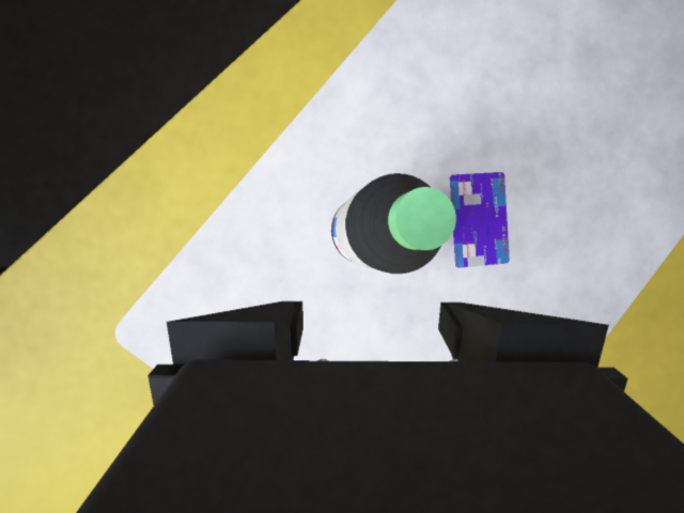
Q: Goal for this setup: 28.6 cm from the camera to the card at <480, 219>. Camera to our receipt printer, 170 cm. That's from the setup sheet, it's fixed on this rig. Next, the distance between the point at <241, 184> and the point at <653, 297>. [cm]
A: 41.9 cm
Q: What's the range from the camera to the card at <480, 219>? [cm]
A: 32.6 cm
